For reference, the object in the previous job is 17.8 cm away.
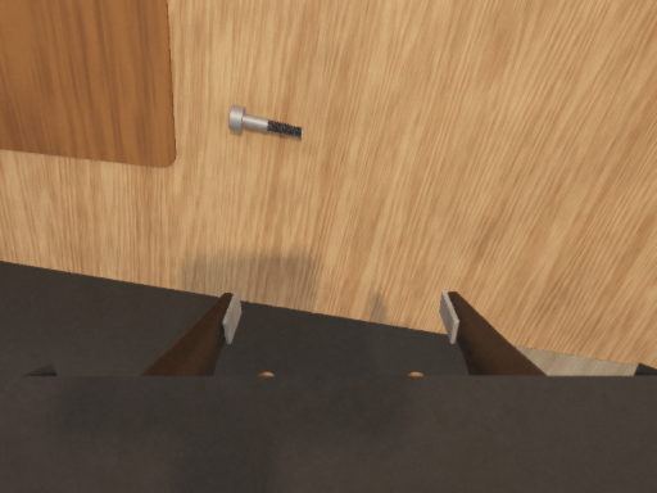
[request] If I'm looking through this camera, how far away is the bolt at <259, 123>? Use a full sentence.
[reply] Relative to the camera, the bolt at <259, 123> sits at a depth of 24.8 cm.
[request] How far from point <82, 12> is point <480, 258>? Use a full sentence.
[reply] As the crow flies, point <480, 258> to point <82, 12> is 29.6 cm.
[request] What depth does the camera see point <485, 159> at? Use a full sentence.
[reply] The camera sees point <485, 159> at a depth of 27 cm.
